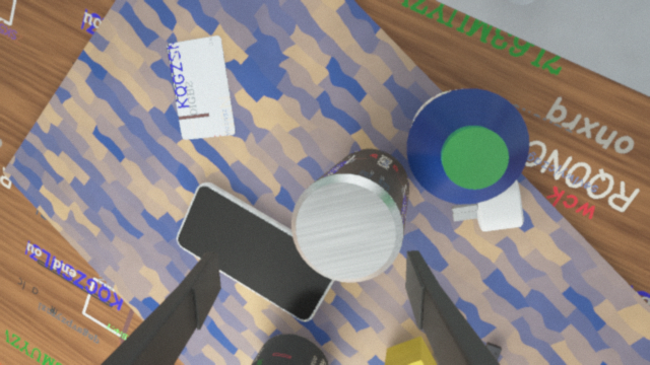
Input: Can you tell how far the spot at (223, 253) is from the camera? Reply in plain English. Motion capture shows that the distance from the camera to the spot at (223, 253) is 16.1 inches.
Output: It's 16.1 inches, as stated.
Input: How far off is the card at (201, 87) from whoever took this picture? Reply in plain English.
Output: 15.2 inches.
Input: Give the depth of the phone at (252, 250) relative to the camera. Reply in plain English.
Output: Depth: 15.8 inches.
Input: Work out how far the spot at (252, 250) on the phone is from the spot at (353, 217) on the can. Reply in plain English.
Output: 7.4 inches
